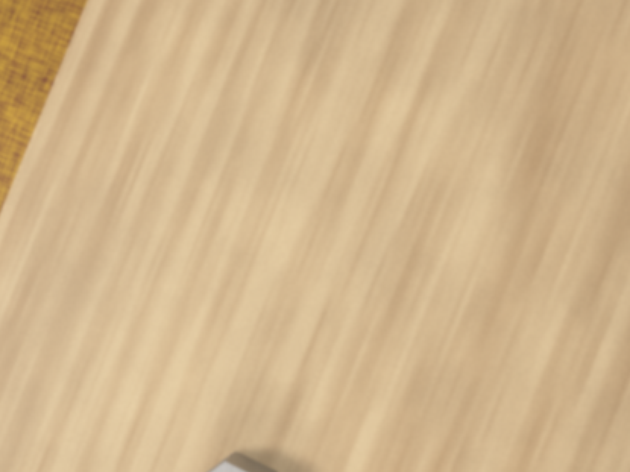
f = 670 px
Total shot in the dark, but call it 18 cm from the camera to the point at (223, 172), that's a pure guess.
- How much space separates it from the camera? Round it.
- Around 22 cm.
